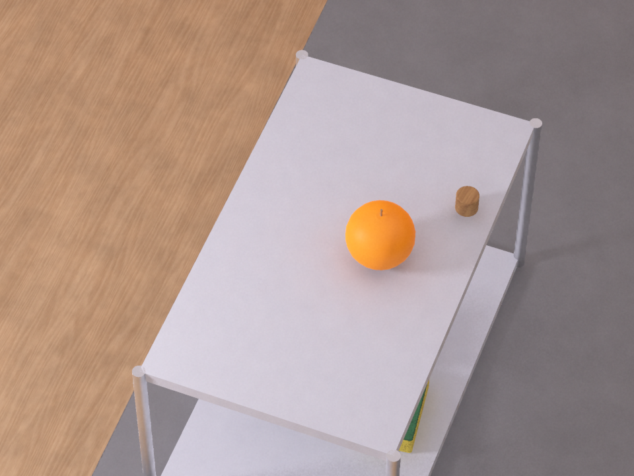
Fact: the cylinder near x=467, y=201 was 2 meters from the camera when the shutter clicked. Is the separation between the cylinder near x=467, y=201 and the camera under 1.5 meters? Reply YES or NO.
NO
